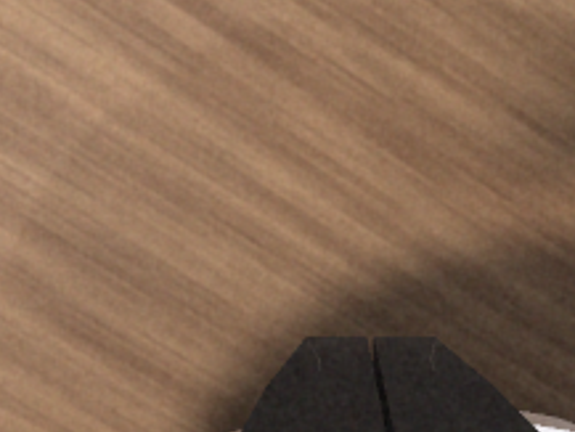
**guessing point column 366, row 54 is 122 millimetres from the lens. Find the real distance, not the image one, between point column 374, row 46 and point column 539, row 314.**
74 millimetres

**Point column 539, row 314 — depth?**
186 millimetres

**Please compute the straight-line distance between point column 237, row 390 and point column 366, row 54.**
85 millimetres

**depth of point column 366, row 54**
167 millimetres

